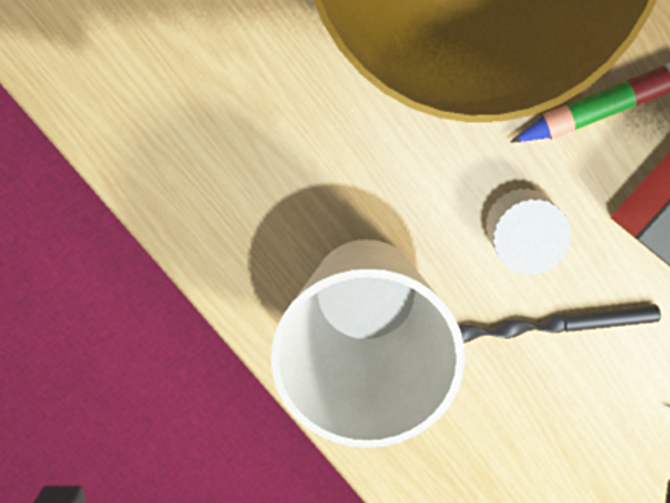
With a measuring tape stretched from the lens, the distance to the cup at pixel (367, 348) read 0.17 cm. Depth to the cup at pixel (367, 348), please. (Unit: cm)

Roughly 40 cm. The 0.17 cm figure must have the wrong number or unit.

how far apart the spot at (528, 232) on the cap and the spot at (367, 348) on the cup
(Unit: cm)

9.9 cm

